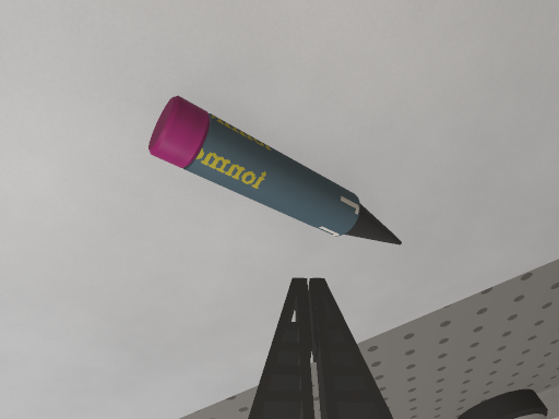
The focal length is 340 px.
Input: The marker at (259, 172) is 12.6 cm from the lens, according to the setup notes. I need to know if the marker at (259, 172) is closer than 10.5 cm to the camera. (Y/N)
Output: N
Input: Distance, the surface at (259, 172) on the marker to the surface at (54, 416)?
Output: 25.7 cm
